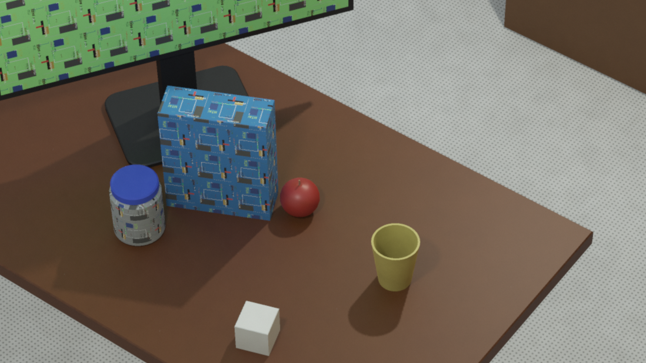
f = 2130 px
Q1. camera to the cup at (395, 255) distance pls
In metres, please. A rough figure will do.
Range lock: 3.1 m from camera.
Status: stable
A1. 3.1 m.

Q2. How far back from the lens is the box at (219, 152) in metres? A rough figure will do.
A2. The depth is 3.1 m.

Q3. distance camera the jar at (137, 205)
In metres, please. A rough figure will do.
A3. 3.1 m from the camera.

